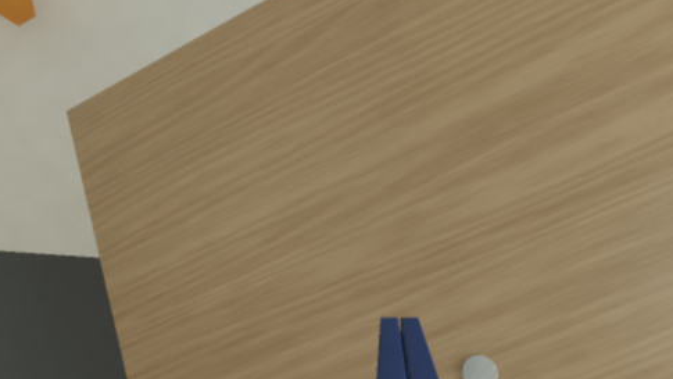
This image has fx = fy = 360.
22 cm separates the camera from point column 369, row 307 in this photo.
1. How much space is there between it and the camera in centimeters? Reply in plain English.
Depth: 22cm.
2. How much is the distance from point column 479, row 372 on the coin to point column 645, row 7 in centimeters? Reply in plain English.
I get 24.5cm.
